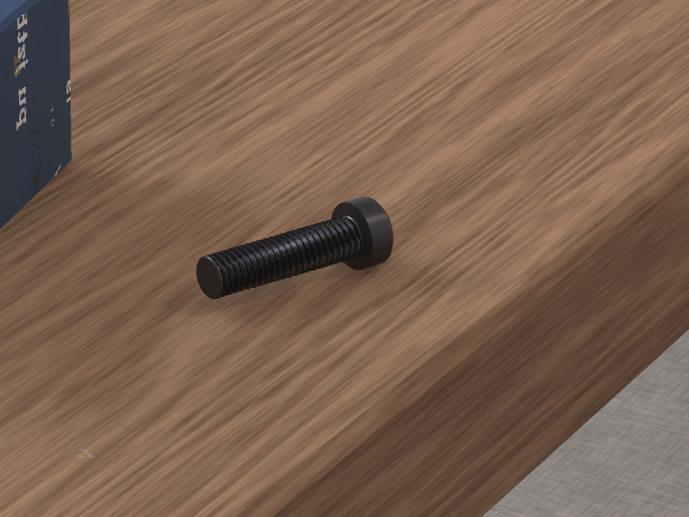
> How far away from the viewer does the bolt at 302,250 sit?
Depth: 47.4 cm.
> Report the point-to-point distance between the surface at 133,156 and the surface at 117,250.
3.3 cm
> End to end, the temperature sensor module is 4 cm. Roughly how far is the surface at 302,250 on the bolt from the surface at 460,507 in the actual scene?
roughly 3.9 cm
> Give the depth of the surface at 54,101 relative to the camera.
It's about 50.3 cm away.
